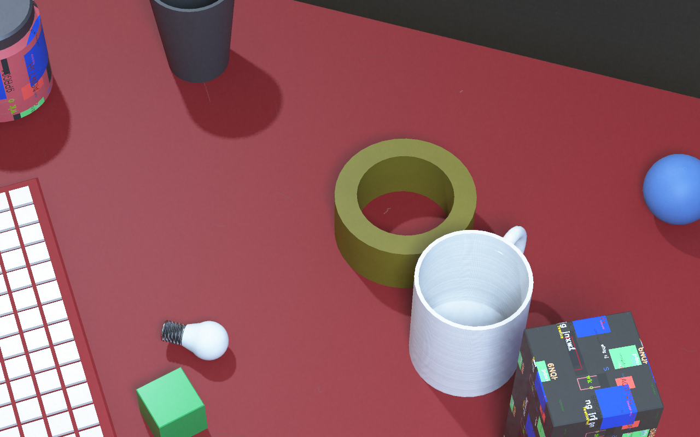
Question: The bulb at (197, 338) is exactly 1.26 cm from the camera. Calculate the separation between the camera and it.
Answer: It looks closer to 1.26 meters, so I'd double-check that 1.26 cm.

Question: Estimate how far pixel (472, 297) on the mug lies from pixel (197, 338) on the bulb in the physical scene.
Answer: 0.22 meters

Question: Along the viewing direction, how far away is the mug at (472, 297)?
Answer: 1.3 meters

